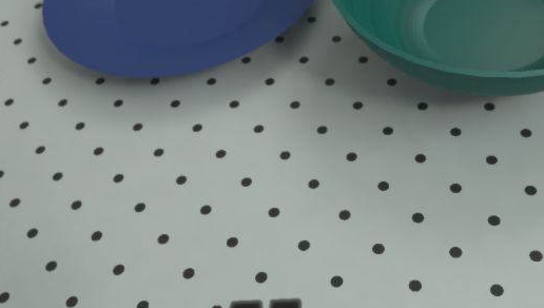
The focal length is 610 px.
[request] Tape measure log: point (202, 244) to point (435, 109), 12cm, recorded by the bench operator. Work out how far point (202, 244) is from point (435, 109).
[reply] 12cm
